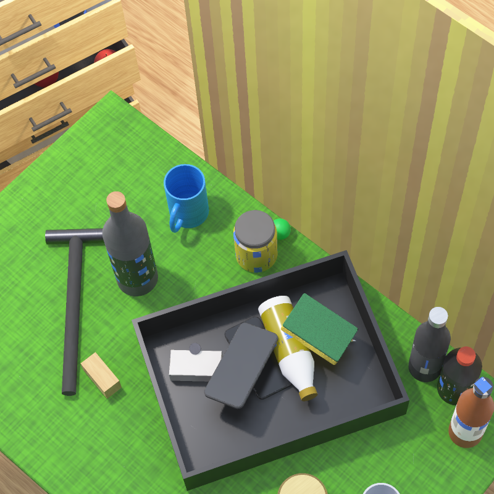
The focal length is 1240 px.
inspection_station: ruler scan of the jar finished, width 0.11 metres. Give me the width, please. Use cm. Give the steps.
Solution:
Real size: about 11.0 cm (from the question)
So the width is 11.0 cm.
